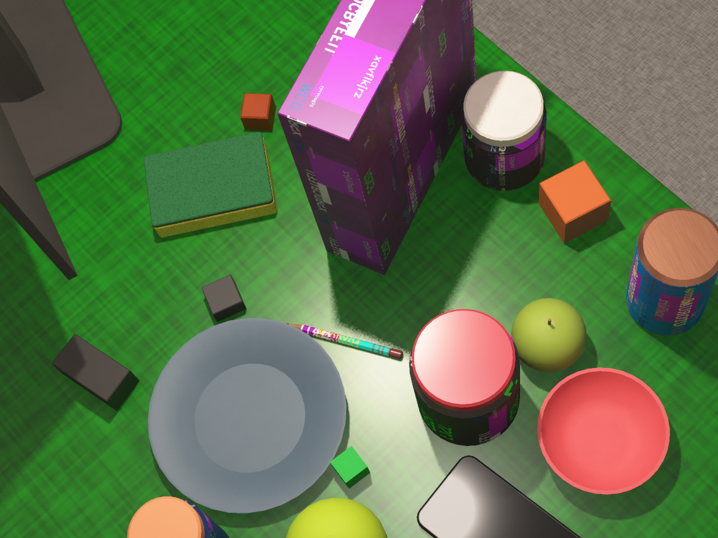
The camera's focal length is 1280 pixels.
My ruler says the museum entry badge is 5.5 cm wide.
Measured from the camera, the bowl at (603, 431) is 105.6 cm away.
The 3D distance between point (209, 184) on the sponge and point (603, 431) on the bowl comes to 40.8 cm.
